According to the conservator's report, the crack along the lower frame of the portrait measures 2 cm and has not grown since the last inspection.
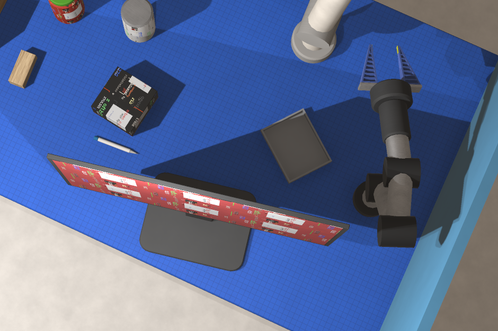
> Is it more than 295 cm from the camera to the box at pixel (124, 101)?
no
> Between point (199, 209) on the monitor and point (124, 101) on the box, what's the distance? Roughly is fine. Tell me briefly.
Around 36 cm, point to point.
